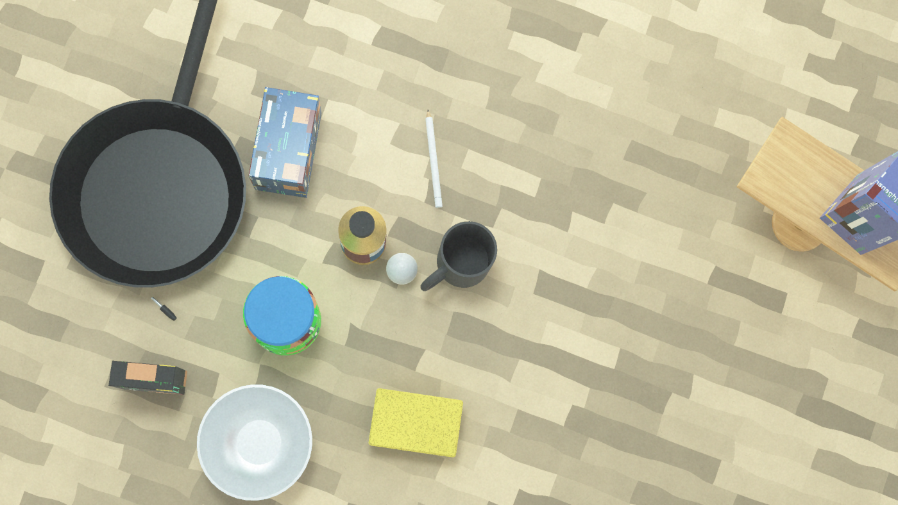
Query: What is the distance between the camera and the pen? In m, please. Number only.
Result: 1.43
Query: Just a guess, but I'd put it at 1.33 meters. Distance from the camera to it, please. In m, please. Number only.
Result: 1.43
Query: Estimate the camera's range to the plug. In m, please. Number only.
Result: 1.37
